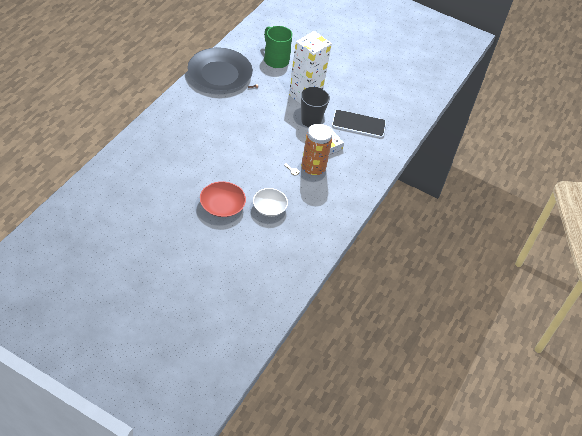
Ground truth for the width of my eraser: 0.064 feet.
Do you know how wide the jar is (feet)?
0.2
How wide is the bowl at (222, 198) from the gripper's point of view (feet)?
0.4
